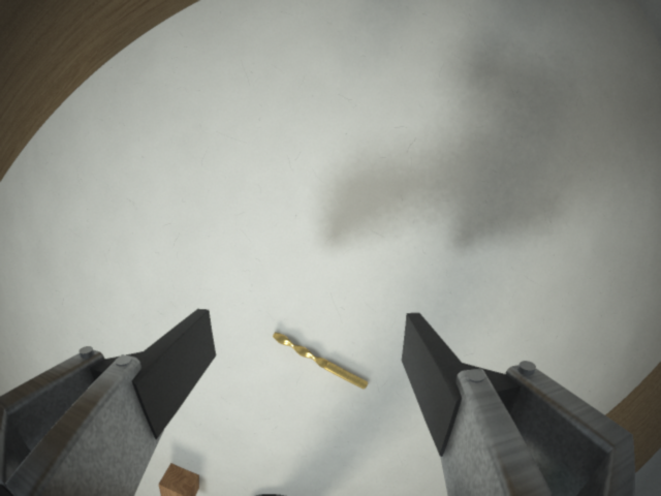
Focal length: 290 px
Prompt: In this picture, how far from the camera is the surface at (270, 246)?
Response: 19.5 cm from the camera.

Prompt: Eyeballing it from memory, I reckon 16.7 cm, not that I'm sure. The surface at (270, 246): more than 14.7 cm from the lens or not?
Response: Yep

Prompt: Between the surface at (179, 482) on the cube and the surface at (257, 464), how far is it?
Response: Somewhere around 10.8 cm.

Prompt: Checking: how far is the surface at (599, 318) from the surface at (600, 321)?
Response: About 0.6 cm apart.

